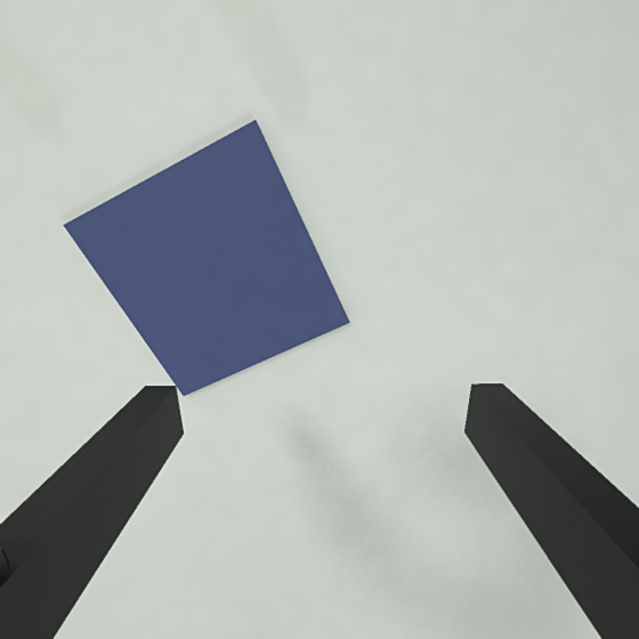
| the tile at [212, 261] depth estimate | 0.145 meters |
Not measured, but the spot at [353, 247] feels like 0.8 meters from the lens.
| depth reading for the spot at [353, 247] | 0.146 meters |
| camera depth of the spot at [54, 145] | 0.131 meters |
